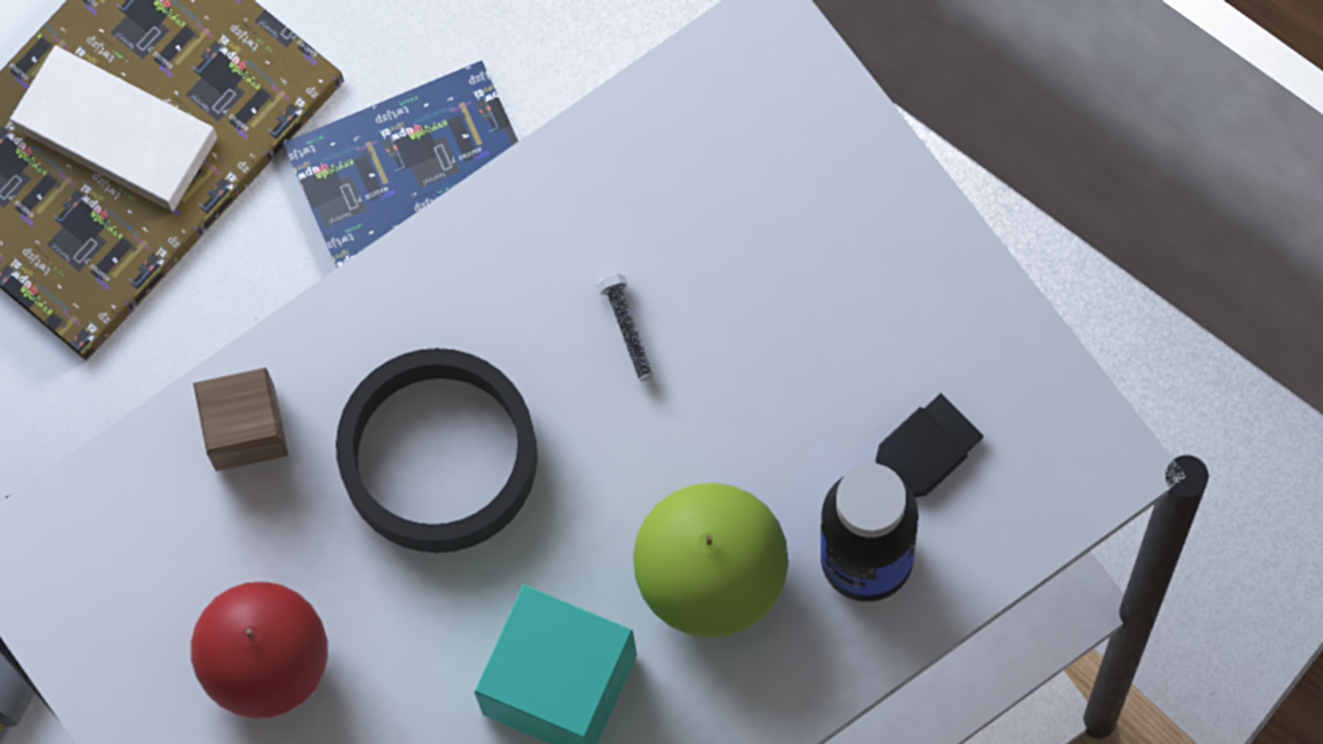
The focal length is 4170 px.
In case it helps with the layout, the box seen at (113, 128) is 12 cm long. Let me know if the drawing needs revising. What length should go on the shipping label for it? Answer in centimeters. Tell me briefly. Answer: From what you told me, 12 centimeters.
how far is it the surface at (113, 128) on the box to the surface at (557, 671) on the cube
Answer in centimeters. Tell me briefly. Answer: 84 centimeters
